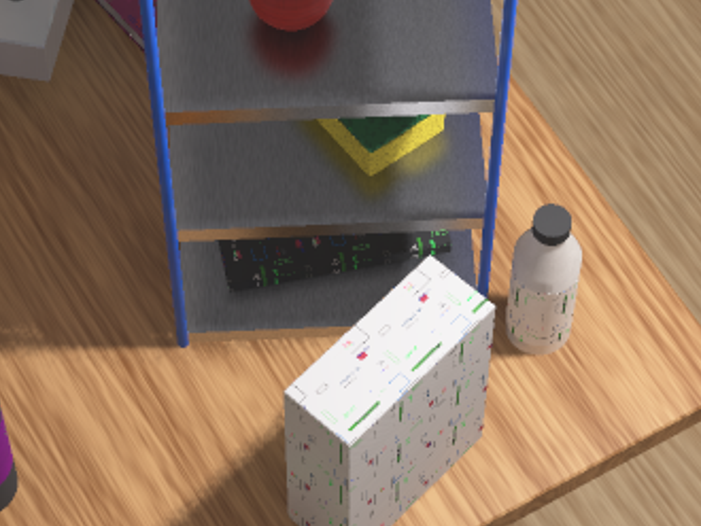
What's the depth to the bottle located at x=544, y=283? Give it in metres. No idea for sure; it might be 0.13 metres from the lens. 1.92
